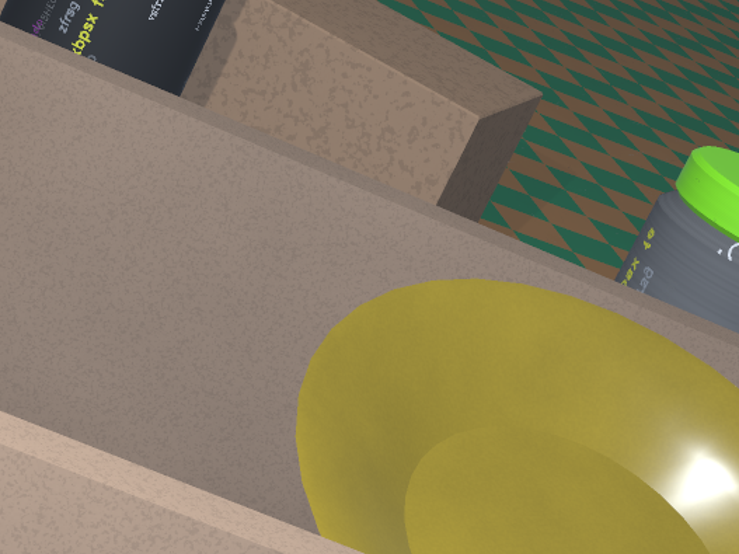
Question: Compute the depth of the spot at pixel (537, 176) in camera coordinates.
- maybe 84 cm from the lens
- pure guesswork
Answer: About 137.3 cm.

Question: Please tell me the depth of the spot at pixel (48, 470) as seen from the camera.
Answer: About 50 cm.

